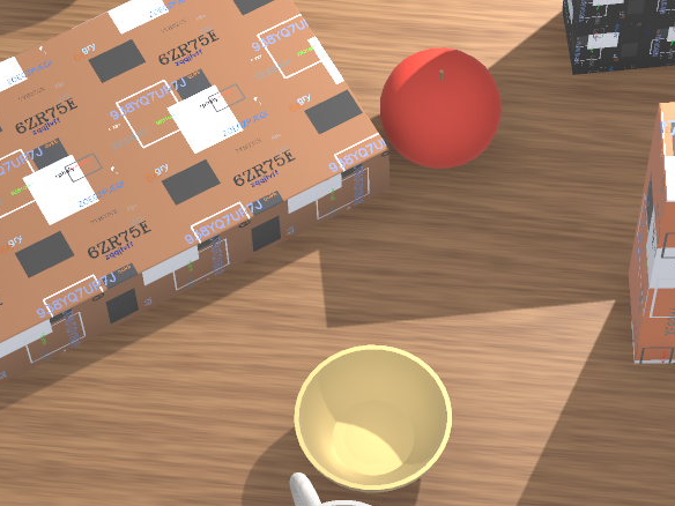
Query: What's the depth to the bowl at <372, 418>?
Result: 5.5ft
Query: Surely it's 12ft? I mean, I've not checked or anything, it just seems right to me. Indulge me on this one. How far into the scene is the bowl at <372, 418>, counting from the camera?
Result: 5.5ft
